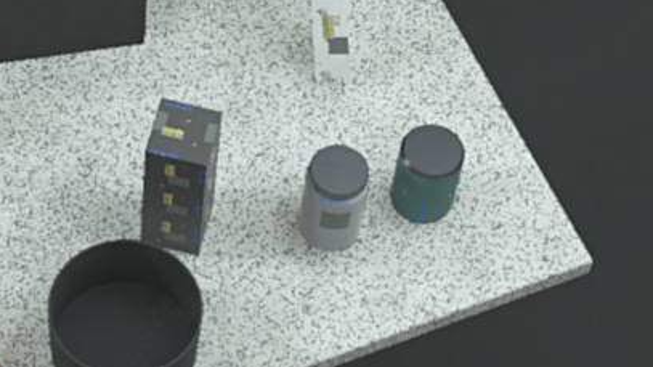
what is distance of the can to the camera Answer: 2.7 m
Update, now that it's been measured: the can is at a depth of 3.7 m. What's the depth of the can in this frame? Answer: 3.7 m
